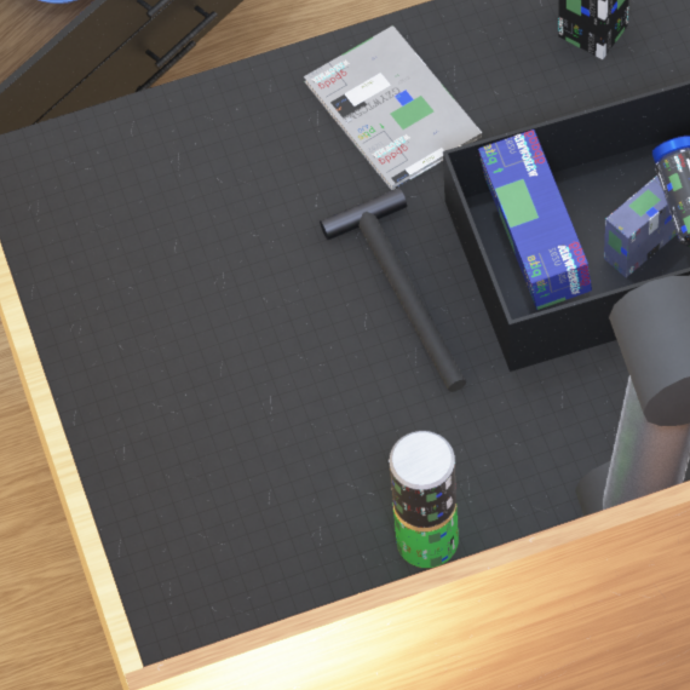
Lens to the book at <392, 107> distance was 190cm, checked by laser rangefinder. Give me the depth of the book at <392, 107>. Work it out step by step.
Depth ≈ 190.0 cm (from the question)
There's nothing to calculate: the depth is 190.0 cm.
